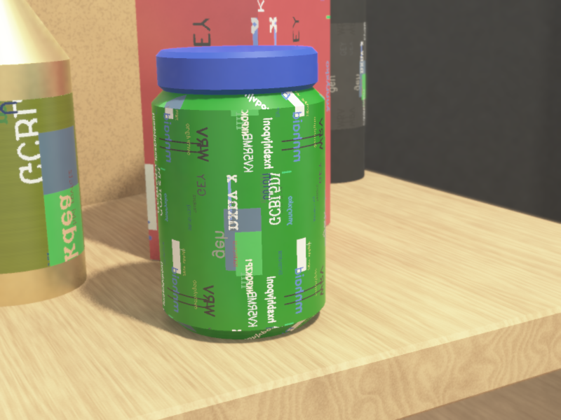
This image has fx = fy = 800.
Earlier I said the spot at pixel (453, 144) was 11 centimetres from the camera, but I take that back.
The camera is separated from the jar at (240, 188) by 29 centimetres.
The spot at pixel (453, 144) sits 299 centimetres from the camera.
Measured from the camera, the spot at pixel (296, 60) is 29 centimetres away.
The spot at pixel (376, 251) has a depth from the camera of 42 centimetres.
